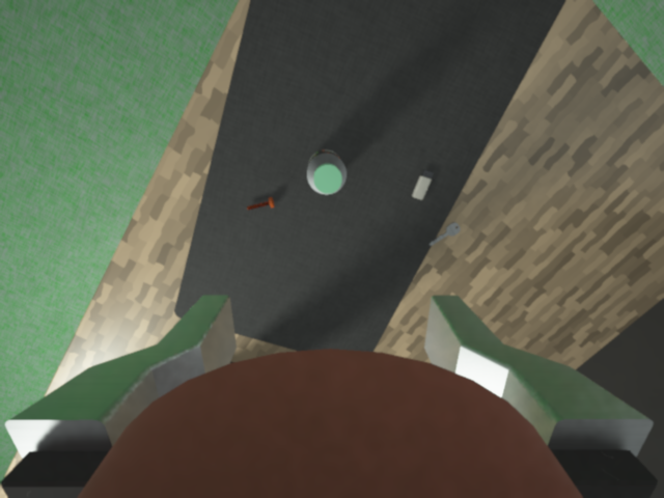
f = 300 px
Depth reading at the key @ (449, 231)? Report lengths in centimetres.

roughly 46.5 cm

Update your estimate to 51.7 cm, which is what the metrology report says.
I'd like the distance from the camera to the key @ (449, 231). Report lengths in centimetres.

51.7 cm

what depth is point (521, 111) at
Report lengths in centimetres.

roughly 45.4 cm

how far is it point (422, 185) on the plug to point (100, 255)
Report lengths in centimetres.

roughly 150.4 cm

